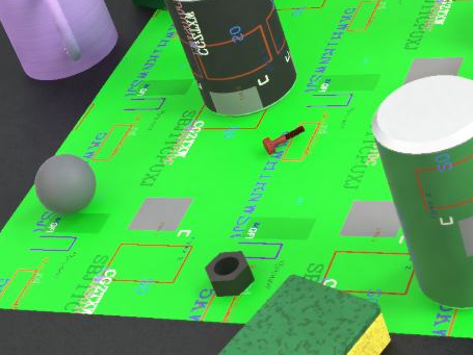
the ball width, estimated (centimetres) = 4
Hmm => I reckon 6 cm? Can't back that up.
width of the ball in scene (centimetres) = 4
